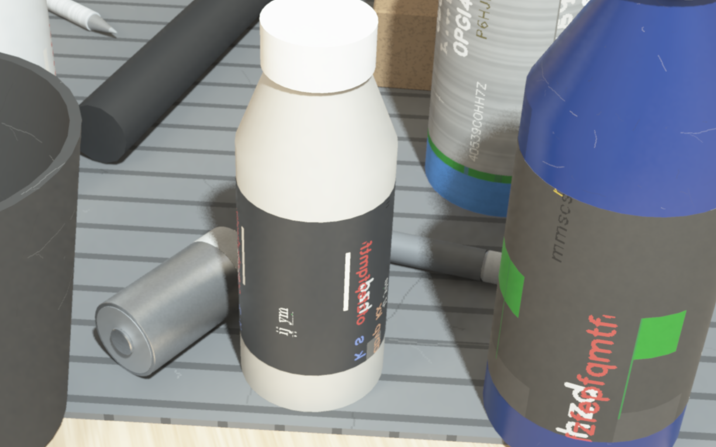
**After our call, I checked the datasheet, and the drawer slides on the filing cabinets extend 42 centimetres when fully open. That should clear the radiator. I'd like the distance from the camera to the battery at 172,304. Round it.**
I'd estimate 37 centimetres.

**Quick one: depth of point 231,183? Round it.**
Estimated at 46 centimetres.

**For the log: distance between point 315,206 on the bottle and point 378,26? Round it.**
About 20 centimetres, straight-line.

